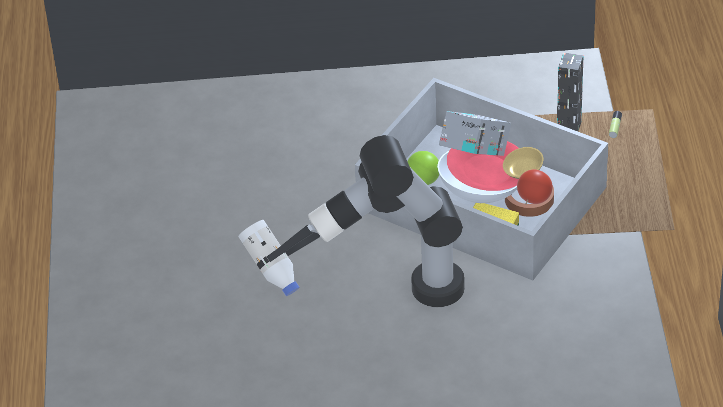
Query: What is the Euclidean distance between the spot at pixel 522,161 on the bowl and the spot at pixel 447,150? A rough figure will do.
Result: ~0.2 m.
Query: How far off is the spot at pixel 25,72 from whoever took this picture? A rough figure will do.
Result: ~6.3 m.
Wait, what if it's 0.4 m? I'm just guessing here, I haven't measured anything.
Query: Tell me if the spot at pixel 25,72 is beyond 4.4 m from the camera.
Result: Yes.
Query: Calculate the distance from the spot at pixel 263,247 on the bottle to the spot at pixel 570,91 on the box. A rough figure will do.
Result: ~0.8 m.
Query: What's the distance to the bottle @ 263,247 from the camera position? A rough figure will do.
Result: ~4.2 m.
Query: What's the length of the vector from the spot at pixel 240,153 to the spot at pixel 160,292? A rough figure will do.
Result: ~0.4 m.
